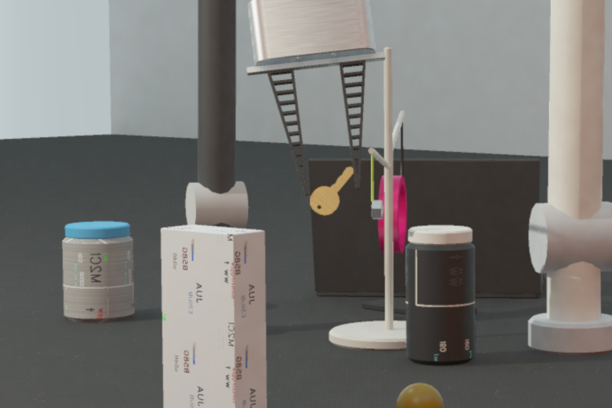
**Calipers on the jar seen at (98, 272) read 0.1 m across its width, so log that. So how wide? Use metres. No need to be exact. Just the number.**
0.1

